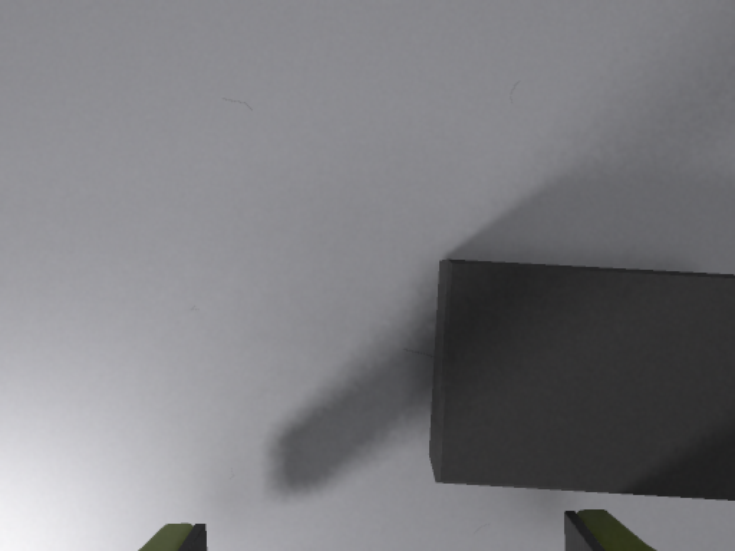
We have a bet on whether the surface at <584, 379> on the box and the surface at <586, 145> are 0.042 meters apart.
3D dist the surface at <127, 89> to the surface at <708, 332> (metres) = 0.134
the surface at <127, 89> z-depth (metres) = 0.16
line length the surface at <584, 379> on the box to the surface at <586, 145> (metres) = 0.054
